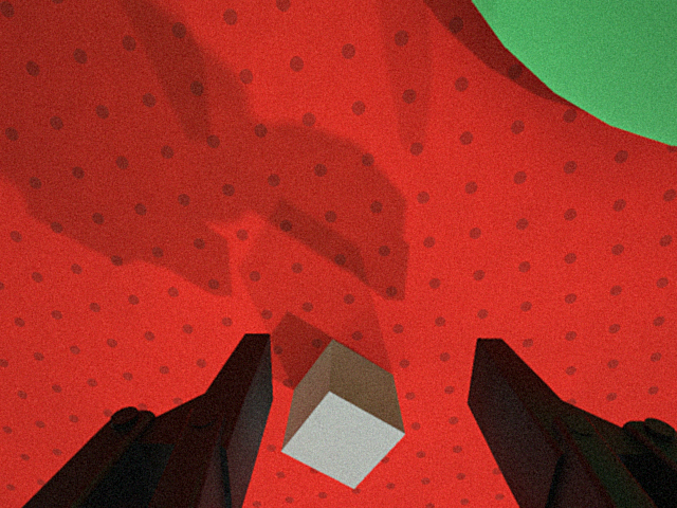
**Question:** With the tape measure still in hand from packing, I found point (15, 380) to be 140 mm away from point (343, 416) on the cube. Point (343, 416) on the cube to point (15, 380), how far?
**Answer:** That's given as 140 mm.

